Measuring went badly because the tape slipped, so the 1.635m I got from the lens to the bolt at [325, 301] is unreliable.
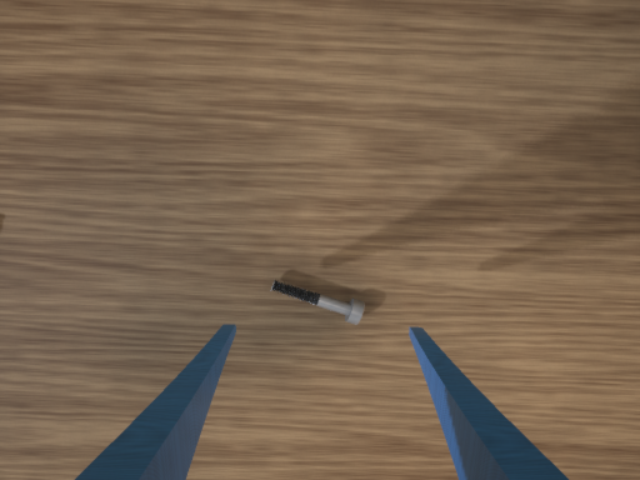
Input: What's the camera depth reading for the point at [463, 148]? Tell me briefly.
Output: It's 0.166m away.
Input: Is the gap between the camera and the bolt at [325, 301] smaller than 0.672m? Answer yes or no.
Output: yes
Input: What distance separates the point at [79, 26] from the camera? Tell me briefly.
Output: Depth: 0.155m.
